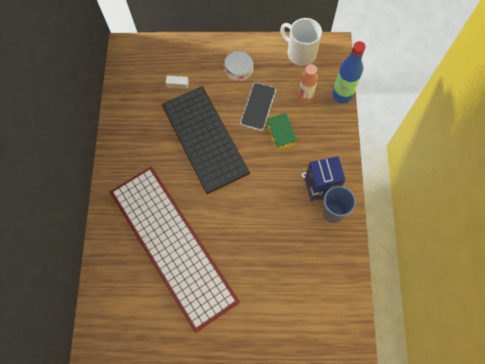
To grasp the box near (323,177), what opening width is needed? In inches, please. 3.1 inches.
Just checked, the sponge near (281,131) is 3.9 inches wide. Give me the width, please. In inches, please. 3.9 inches.
